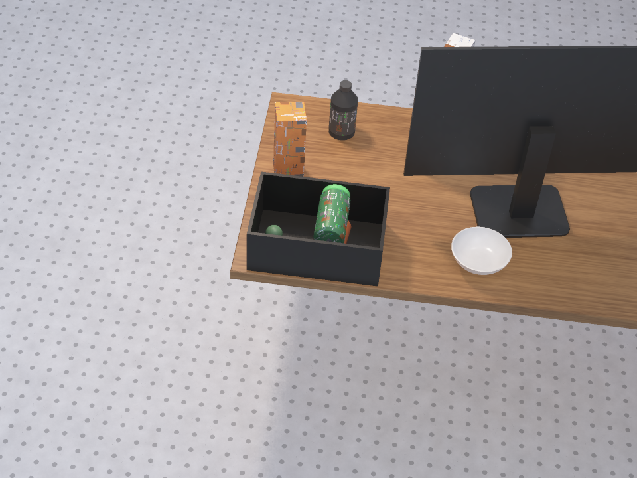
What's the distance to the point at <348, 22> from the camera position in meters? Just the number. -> 4.37
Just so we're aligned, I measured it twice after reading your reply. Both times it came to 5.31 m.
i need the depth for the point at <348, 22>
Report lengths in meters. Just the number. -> 5.31
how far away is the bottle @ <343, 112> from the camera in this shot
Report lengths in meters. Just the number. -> 3.47
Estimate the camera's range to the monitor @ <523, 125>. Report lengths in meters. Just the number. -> 3.12
